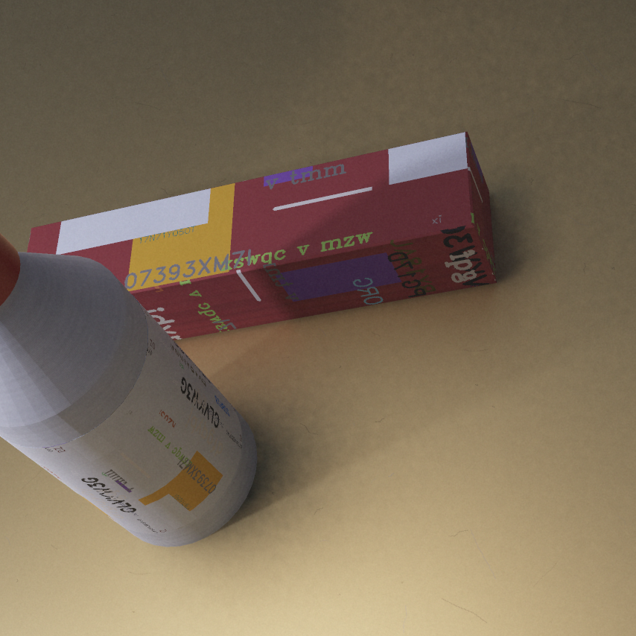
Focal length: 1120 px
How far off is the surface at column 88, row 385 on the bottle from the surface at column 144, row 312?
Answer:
39 millimetres.
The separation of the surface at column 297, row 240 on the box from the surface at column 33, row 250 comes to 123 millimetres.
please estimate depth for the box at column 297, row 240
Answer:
428 millimetres.
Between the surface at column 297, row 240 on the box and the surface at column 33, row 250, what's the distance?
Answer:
123 millimetres.
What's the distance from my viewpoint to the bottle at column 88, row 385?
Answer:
336 millimetres.
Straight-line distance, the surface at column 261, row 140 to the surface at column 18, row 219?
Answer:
130 millimetres.
